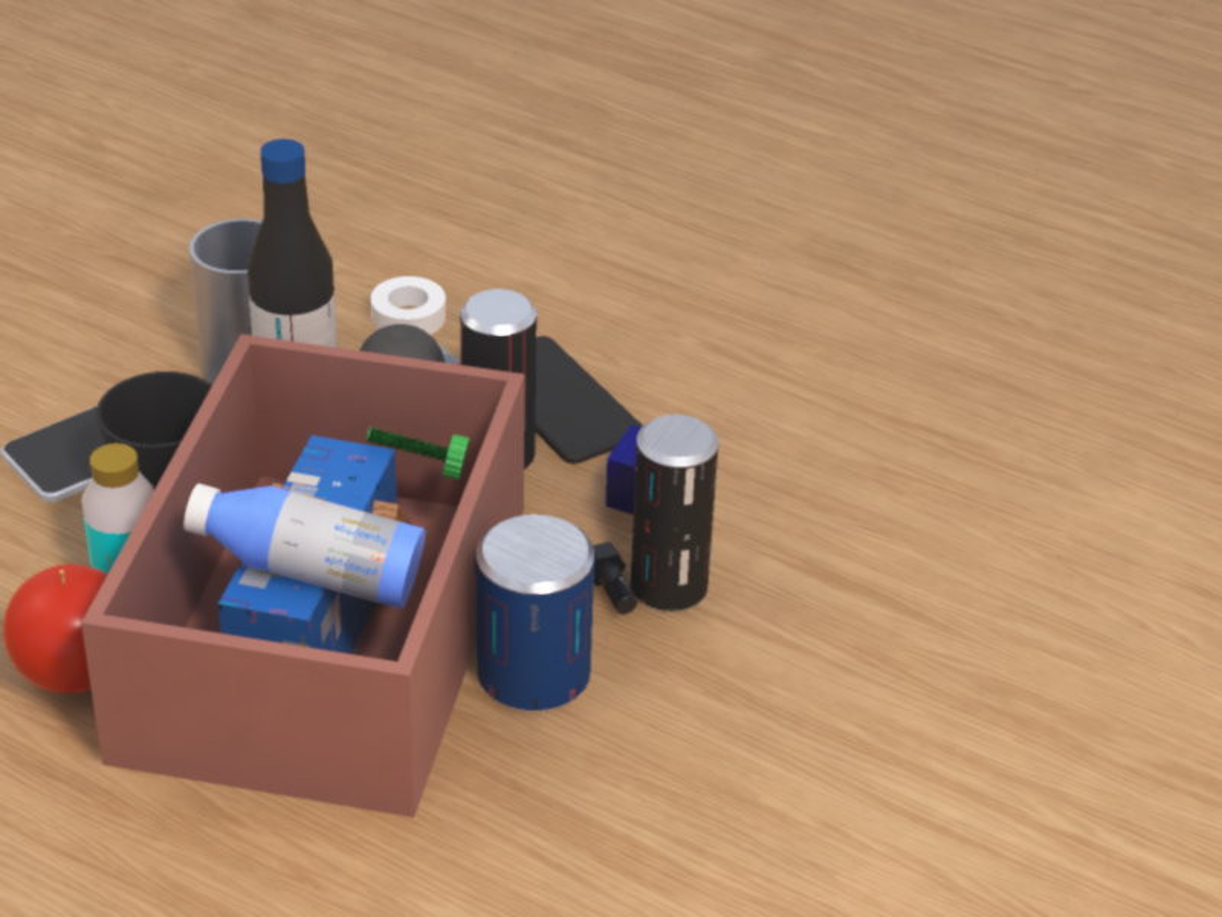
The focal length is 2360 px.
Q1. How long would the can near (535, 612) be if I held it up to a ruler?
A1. It's 0.13 m long.

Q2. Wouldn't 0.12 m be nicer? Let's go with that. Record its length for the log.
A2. I'd put the can near (535, 612) at 0.13 m.

